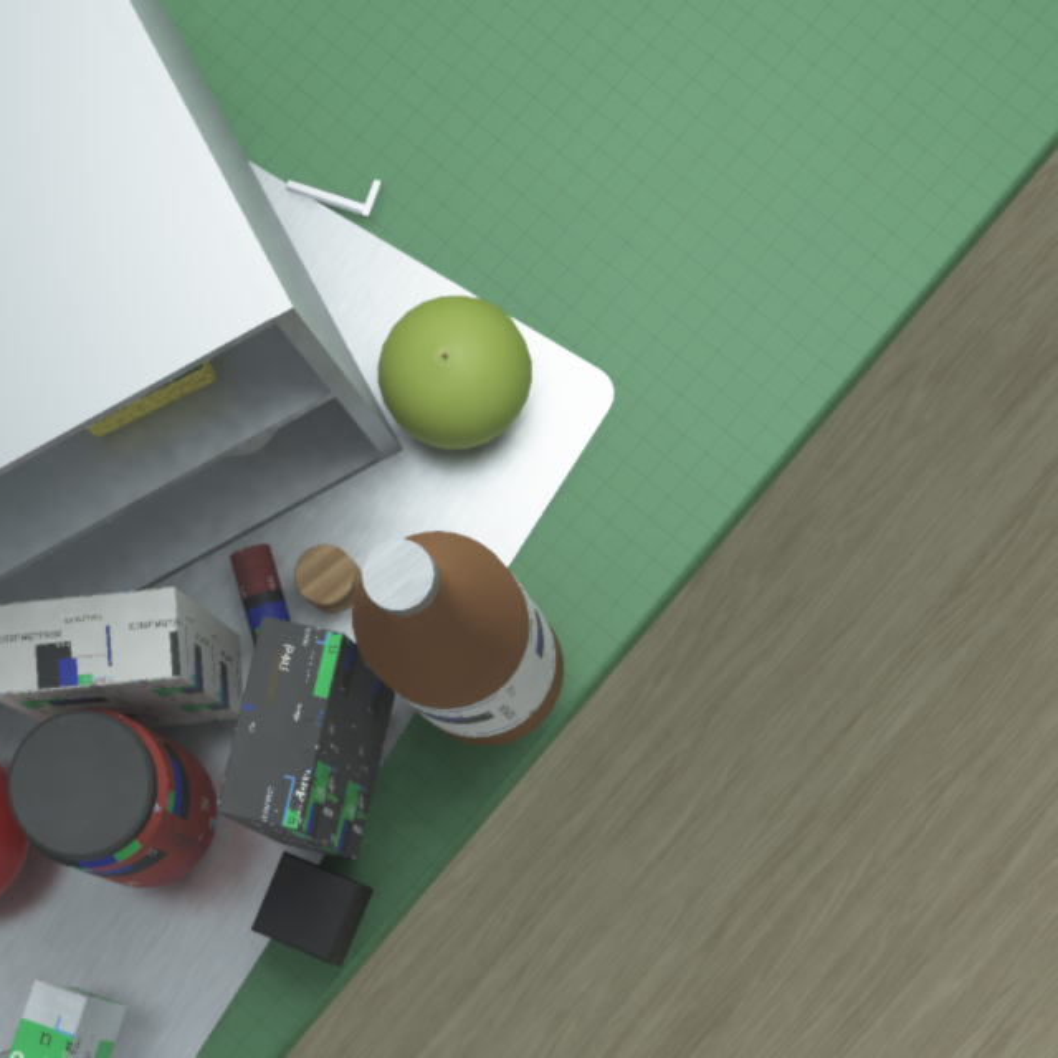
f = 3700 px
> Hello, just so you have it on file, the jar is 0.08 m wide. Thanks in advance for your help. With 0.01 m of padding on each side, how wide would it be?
That comes to 0.1 m.
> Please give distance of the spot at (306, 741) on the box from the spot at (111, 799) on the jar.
I get 0.11 m.
